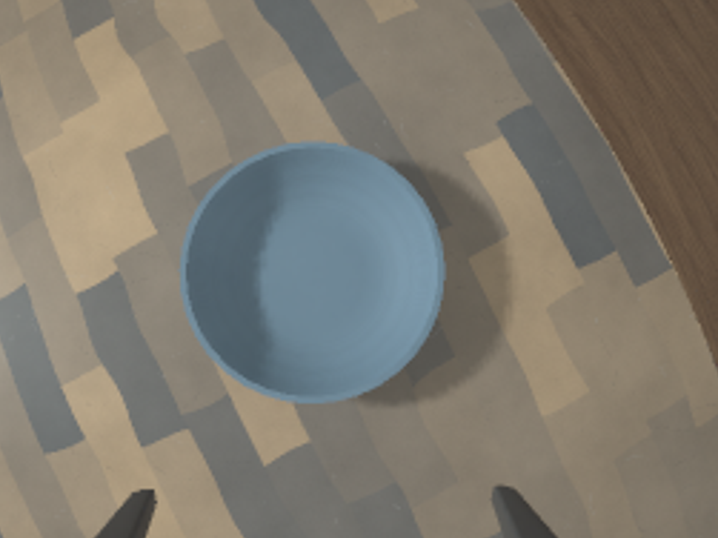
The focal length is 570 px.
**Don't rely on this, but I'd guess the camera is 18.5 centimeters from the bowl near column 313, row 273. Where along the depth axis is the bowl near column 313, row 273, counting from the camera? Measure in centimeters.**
Approx. 26.3 cm.

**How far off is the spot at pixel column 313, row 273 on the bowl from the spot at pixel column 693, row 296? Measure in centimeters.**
Approx. 129.2 cm.

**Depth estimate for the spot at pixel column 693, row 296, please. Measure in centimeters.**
Approx. 123.9 cm.

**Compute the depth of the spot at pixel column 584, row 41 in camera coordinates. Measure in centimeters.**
Approx. 133.5 cm.

